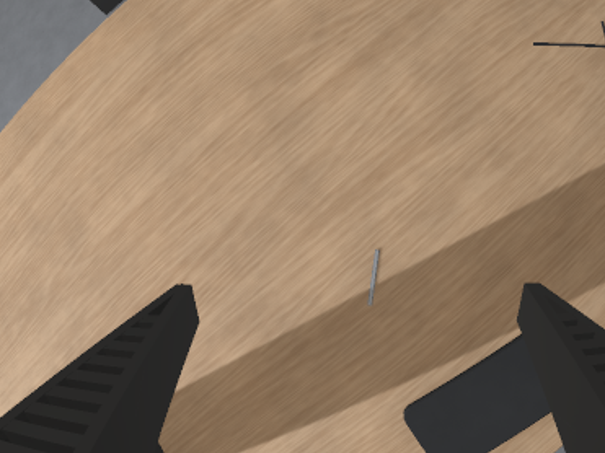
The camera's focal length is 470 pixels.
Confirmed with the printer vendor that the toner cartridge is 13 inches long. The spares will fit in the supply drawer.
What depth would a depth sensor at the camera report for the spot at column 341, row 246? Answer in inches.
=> Around 14.5 inches
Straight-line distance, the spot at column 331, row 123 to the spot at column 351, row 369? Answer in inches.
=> Around 7.8 inches
